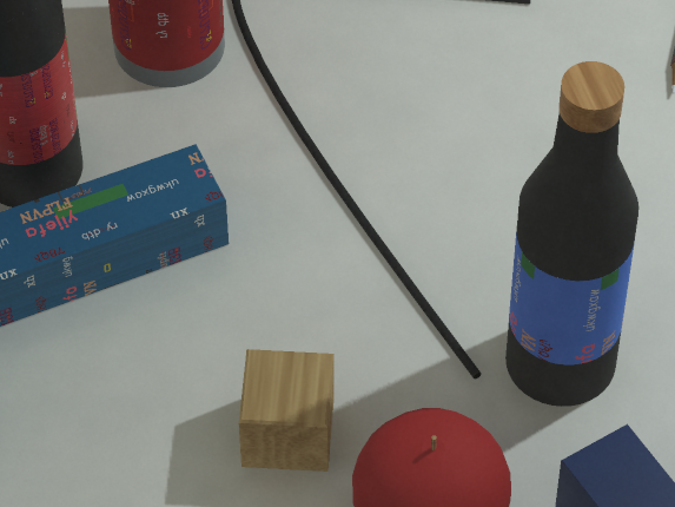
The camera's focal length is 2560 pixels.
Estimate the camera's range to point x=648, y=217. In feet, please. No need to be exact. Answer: 5
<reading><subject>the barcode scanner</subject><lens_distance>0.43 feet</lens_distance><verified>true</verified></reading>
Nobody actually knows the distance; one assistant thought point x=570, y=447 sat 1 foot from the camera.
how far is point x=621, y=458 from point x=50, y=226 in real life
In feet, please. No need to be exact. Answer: 1
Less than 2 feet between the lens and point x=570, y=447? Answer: no
